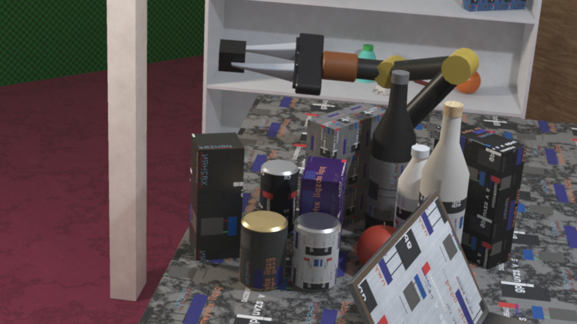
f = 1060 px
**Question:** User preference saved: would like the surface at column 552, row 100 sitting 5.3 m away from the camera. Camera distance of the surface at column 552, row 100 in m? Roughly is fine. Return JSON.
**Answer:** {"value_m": 4.5}

